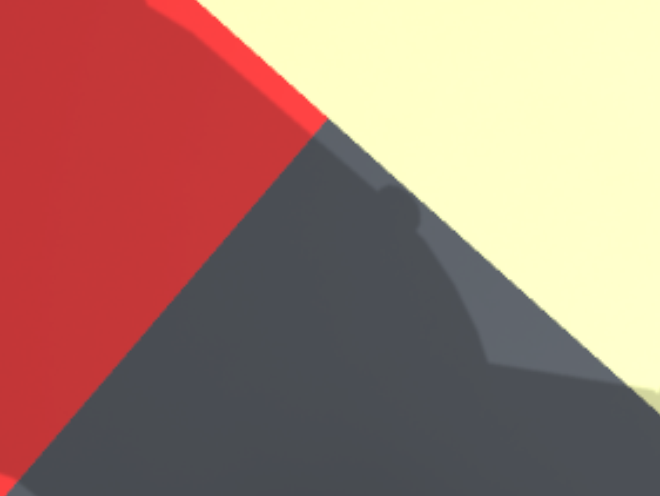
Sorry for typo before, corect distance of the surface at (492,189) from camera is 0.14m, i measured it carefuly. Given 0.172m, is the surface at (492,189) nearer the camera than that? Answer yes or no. Yes
